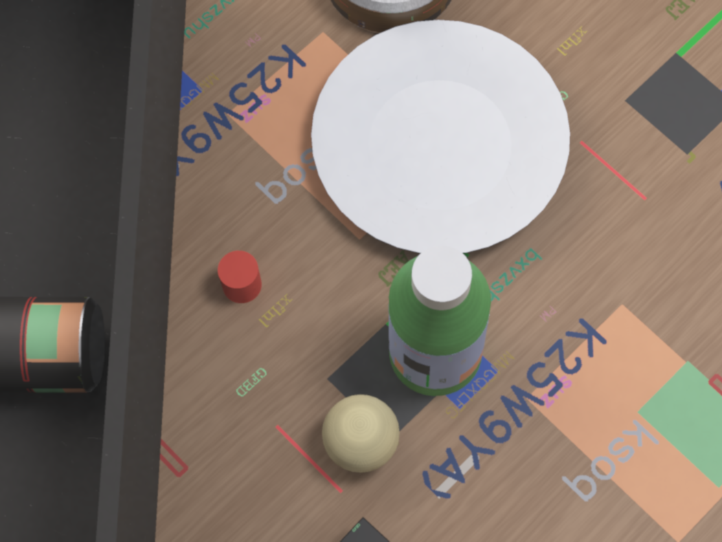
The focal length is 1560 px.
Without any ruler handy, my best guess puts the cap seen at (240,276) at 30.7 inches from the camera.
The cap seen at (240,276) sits 35.1 inches from the camera.
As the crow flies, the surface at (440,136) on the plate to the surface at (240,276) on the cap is 6.1 inches.
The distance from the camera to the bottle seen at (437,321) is 31.3 inches.
